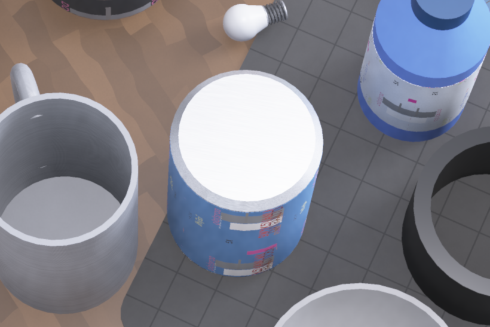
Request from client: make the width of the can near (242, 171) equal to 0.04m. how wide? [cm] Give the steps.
Distance ≈ 92.7 cm
Edge pixels: (168, 165), (315, 181)
Size in the image = √((315 − 168)² + (181 − 165)²) = 148 px
Focal length ≈ 1920 px
Physical size = distance × size in the image ÷ focal length = 92.7 × 148 ÷ 1920 = 7.1 cm
